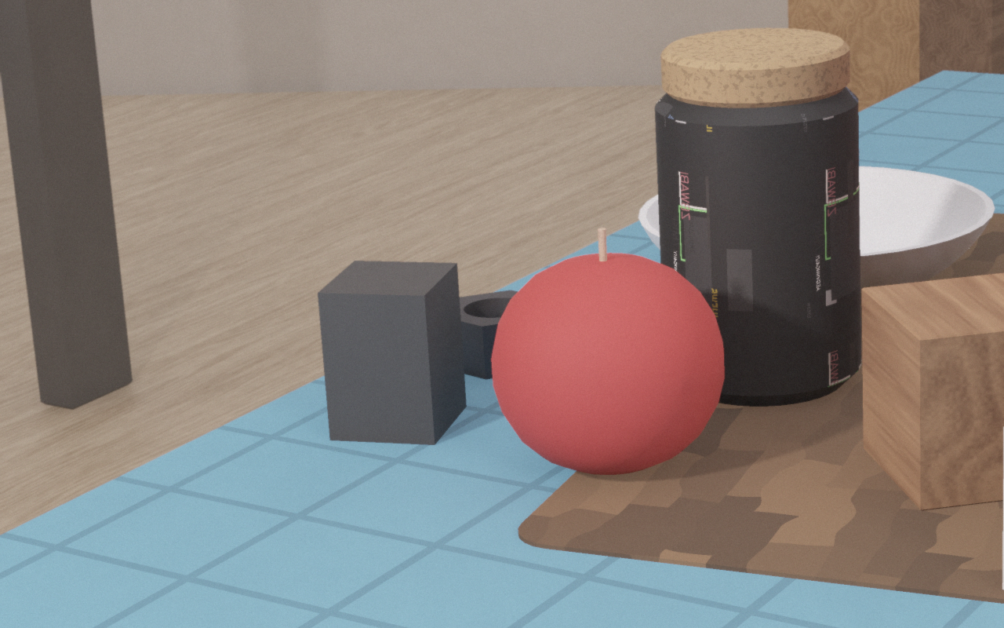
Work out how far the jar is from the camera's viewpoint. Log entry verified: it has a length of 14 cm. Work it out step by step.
Real size ≈ 14.0 cm, as given
Edge pixels: (755, 28), (760, 406)
Size in the image = sqrt((760 - 755)^2 + (406 - 28)^2) = 378 px
Focal length ≈ 2350 px
Depth = focal length * real size / size in the image = 2350 * 14.0 / 378 = 87.0 cm
